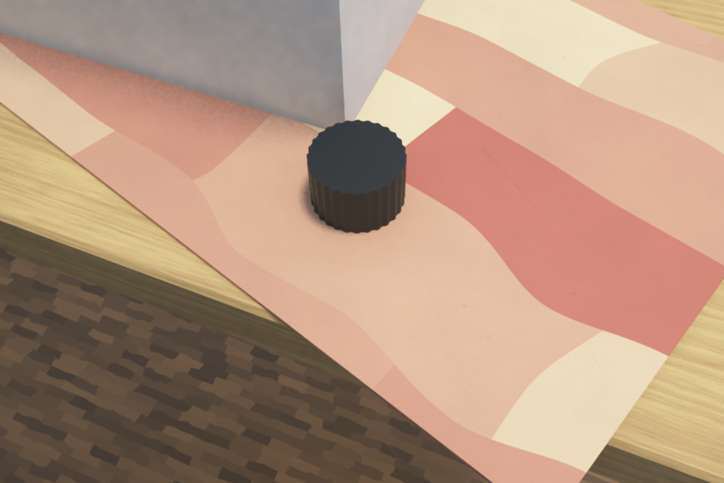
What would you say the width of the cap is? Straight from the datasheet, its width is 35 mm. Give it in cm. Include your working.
Real size ≈ 3.5 cm (as stated)
Answer: 3.5 cm
